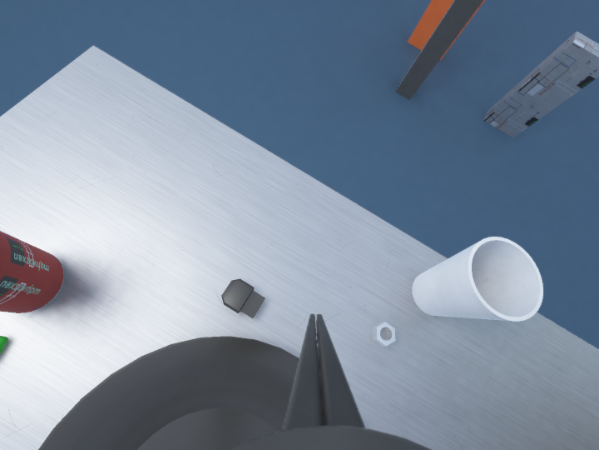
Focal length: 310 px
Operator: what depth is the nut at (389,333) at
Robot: 30.6 cm
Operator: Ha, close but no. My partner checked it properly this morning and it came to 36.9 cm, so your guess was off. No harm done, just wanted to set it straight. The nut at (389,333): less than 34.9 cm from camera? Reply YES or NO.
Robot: NO
